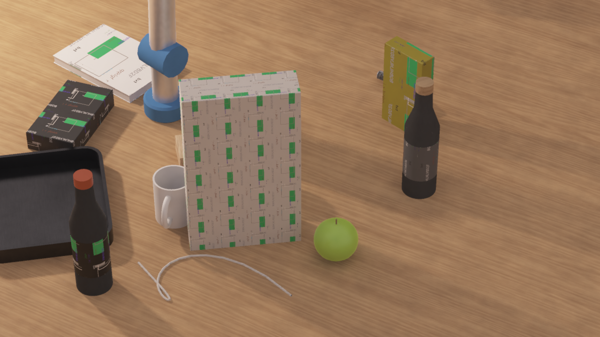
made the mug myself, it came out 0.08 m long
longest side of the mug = 0.08 m.
